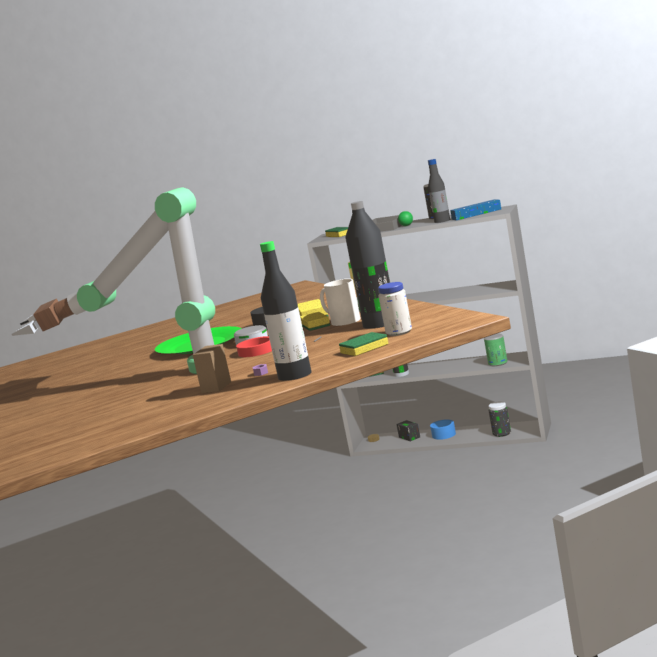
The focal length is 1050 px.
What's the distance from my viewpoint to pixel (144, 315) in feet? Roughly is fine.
About 18 feet.
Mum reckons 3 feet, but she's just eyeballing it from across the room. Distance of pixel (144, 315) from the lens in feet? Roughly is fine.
About 18 feet.
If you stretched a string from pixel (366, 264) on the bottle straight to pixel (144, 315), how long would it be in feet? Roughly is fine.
About 10 feet.
